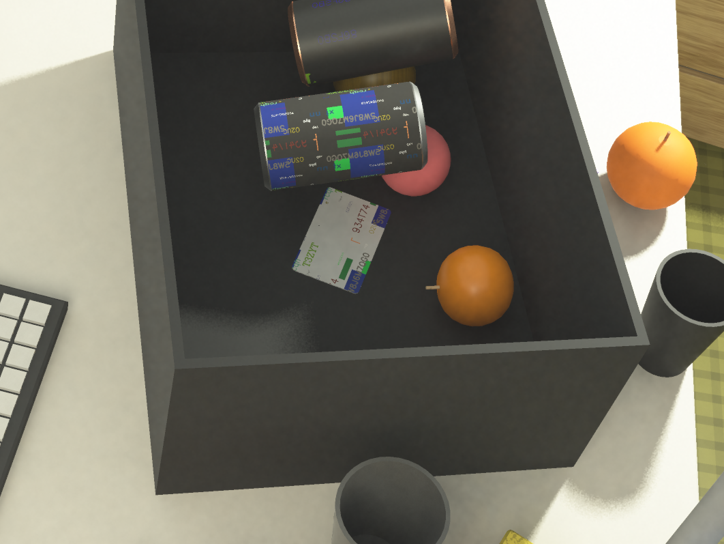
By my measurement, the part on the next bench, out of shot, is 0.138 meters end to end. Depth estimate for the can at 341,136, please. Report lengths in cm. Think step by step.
Physical span ≈ 12.1 cm
Edges: (259, 147), (425, 124)
Span in pixels = √((425 − 259)² + (147 − 124)²) = 168 px
Focal length ≈ 1550 px
Distance from the camera = focal length × physical span / span in pixels = 1550 × 12.1 / 168 = 111.6 cm
